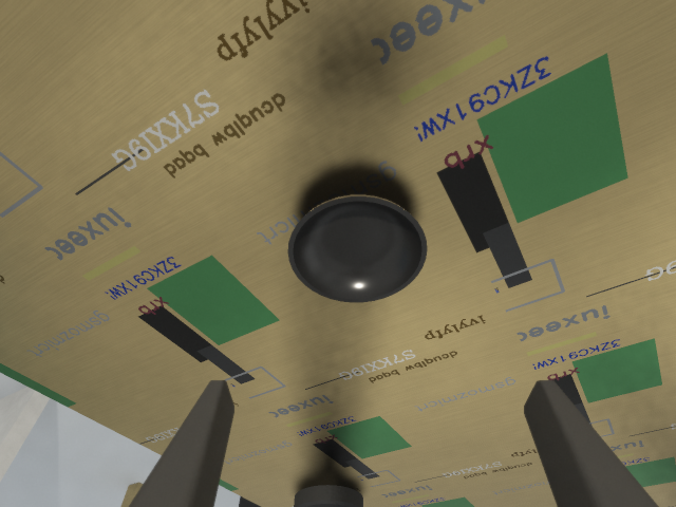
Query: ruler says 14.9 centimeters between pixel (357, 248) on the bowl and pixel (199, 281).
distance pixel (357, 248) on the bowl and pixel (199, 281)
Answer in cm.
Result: 14.9 centimeters.
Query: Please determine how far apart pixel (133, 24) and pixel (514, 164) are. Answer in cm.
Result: 26 centimeters.
